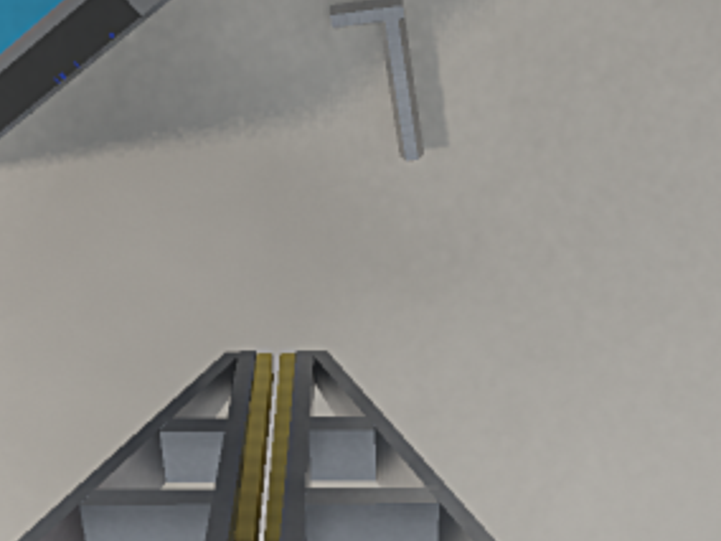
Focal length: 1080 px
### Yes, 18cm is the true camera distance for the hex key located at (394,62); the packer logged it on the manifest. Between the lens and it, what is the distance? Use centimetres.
18cm.

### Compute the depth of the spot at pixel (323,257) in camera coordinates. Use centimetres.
20.8cm.

